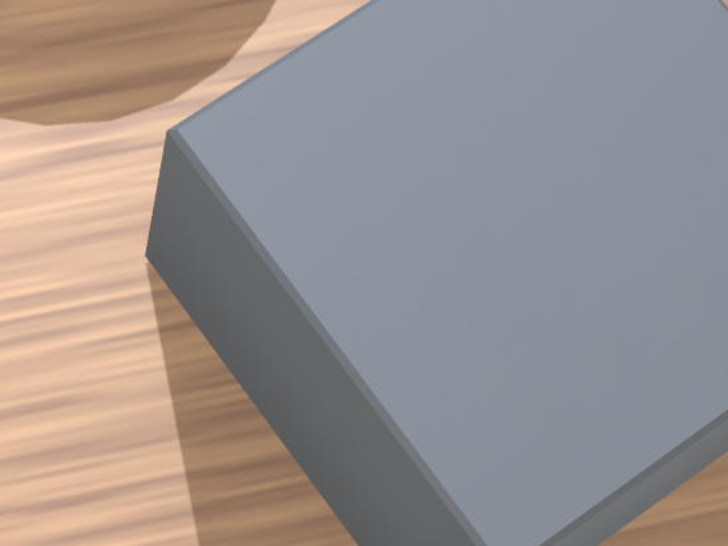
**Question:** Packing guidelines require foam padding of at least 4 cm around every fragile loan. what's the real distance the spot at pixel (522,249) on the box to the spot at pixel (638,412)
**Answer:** It comes to 2.2 cm.

